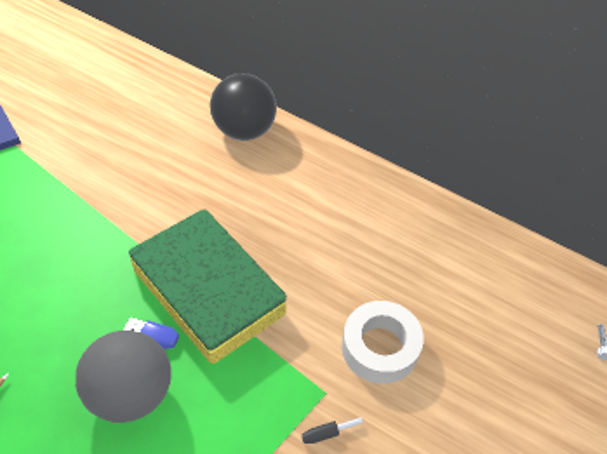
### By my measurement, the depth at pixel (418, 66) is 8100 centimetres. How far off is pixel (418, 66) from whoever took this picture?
I think there's been a mix-up: it looks like 78.2 centimetres, not 8100 centimetres.

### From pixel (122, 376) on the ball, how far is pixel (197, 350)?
7.8 centimetres.

